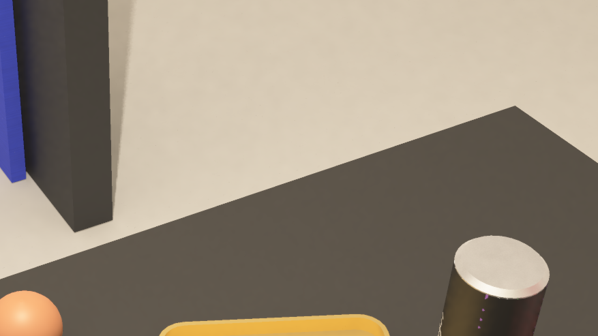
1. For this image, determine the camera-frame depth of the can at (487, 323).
30.7 inches
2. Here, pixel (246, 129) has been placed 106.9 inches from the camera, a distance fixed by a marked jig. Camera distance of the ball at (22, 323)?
31.5 inches
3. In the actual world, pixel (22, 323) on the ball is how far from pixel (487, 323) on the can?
12.9 inches
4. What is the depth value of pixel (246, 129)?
106.9 inches
